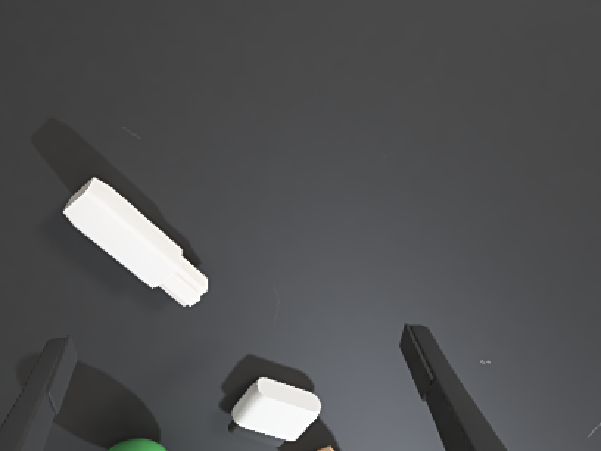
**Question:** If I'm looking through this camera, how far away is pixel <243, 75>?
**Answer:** 12.8 centimetres.

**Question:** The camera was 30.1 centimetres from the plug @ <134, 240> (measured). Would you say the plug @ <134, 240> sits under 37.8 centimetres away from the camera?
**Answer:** Yep.

